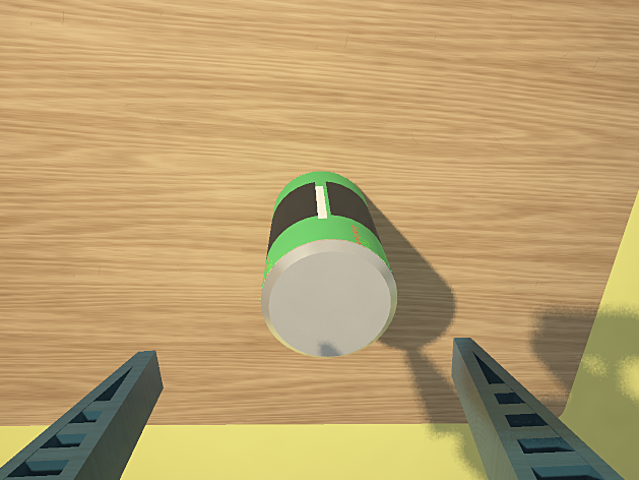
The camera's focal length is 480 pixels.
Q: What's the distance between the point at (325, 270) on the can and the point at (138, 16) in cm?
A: 19.1 cm
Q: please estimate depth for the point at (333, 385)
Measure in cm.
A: 40.1 cm
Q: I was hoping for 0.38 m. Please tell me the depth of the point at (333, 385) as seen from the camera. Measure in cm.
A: 40.1 cm
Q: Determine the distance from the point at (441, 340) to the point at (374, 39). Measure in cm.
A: 23.5 cm
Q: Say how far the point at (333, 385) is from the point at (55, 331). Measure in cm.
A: 21.8 cm
